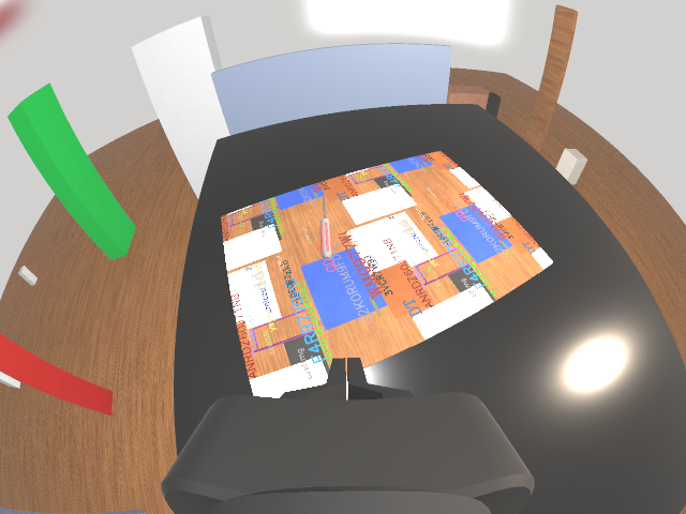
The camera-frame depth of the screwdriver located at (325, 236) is 29.7 cm.
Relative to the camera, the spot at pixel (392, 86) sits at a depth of 65.2 cm.
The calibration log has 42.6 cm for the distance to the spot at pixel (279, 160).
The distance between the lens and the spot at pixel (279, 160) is 42.6 cm.
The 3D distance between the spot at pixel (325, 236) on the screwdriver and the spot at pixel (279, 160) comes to 20.9 cm.
